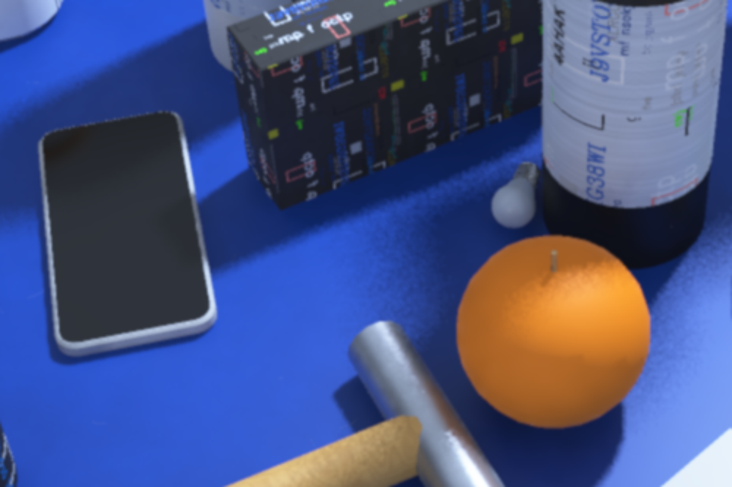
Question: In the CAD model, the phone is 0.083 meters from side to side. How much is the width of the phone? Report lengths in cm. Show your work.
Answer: Actual size = 8.3 cm (from the question)
No estimate is needed, so the answer is 8.3 cm.
